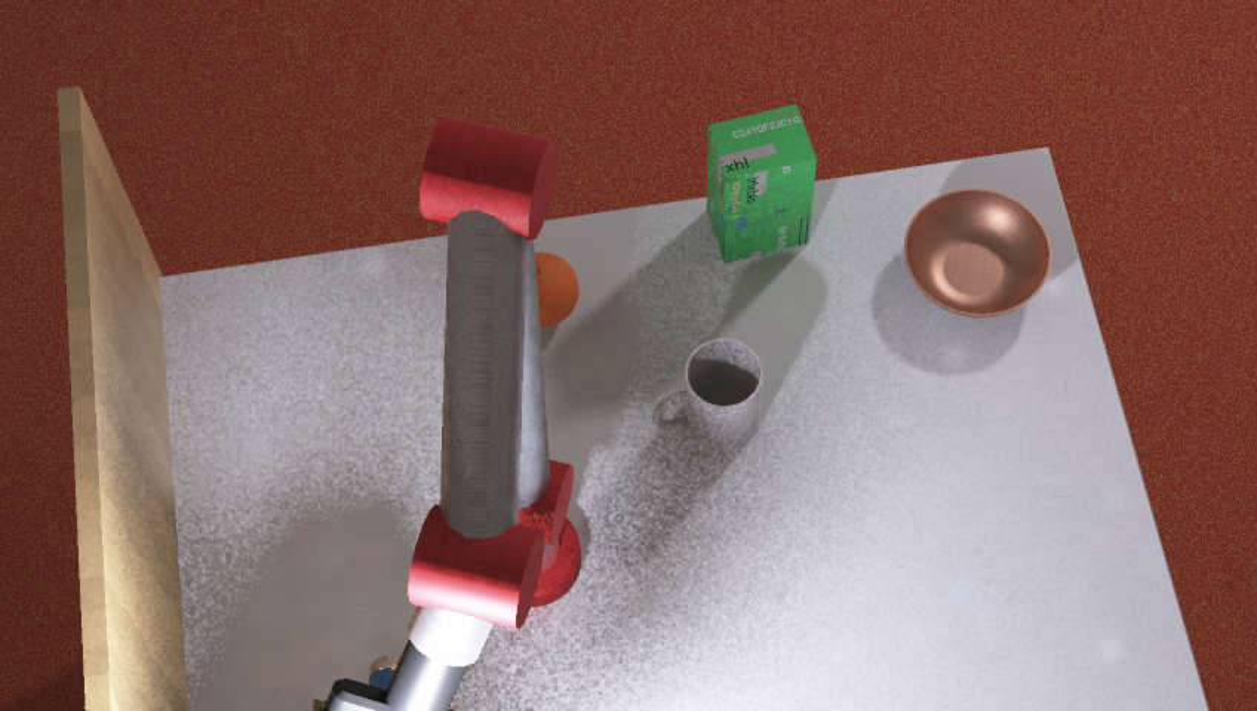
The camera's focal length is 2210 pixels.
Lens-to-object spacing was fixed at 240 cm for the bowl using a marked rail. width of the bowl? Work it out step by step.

Depth ≈ 240.0 cm (given)
Endpoints: (904, 253), (1051, 253)
Size in the image = 1051 - 904 = 147 px
True size = depth · size in the image / focal length = 240.0 · 147 / 2210 = 16.0 cm
